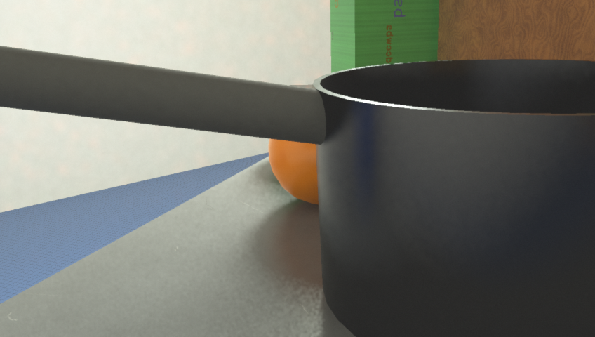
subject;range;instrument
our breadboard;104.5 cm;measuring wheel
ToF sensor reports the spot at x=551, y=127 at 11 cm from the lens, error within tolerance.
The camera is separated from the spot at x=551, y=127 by 11 cm.
